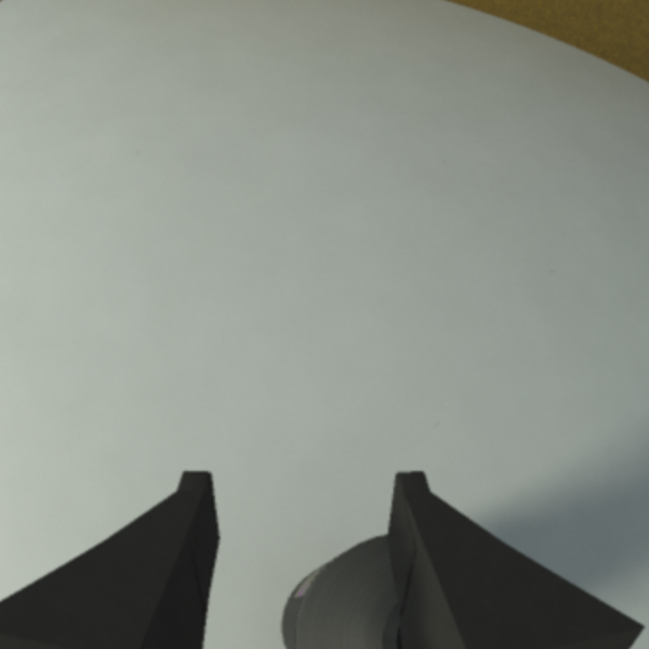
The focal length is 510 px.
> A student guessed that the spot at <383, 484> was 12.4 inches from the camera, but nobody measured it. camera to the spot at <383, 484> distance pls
10.2 inches.
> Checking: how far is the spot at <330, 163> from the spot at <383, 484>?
9.7 inches.
